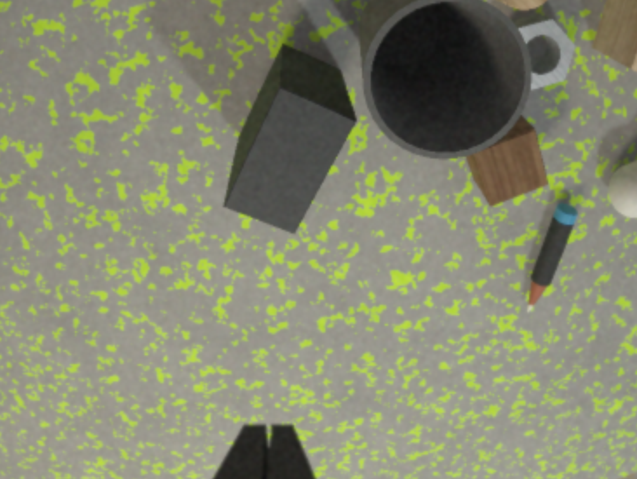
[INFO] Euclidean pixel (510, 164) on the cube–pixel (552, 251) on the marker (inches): 3.8
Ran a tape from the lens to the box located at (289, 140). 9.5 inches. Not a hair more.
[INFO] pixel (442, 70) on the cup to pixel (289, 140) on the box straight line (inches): 4
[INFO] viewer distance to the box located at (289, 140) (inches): 9.5
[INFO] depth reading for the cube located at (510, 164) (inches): 12.1
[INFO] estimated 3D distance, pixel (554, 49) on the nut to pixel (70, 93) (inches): 11.3
